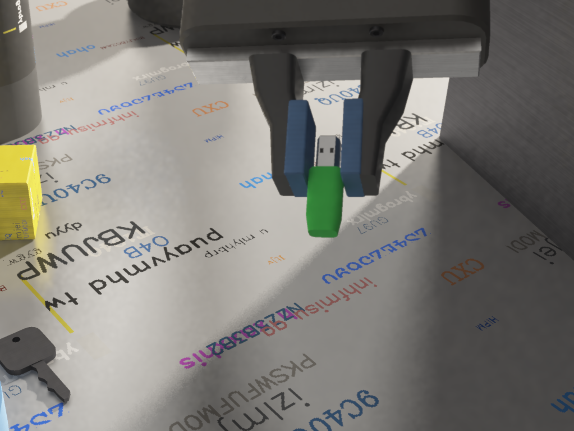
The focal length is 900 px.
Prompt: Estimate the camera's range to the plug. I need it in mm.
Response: 305 millimeters

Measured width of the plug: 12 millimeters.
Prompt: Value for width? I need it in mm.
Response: 12 millimeters

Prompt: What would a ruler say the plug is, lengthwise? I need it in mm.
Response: 36 millimeters

